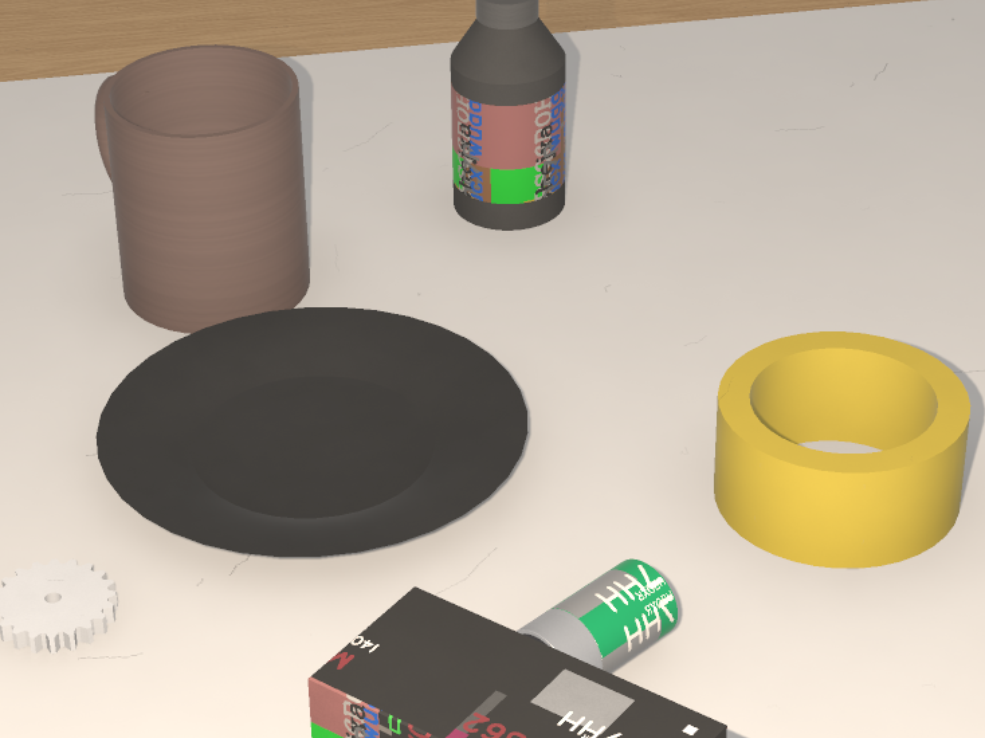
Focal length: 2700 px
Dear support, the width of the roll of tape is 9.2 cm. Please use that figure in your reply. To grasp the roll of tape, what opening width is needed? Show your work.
Actual size = 9.2 cm (given)
So the width is 9.2 cm.
